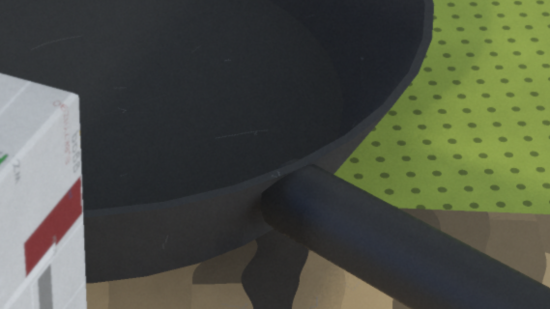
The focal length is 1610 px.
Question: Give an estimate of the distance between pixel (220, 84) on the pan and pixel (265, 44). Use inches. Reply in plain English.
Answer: About 1.2 inches, straight-line.

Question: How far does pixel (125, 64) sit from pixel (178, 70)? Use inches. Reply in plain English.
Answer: roughly 0.8 inches

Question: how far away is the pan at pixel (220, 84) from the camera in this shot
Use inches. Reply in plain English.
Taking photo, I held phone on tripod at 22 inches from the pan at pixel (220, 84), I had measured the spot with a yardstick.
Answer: According to the information above, 22 inches.

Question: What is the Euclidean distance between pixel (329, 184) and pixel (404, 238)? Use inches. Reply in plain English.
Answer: Straight line: 1.4 inches.

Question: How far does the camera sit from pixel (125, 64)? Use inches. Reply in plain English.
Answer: 22.3 inches.

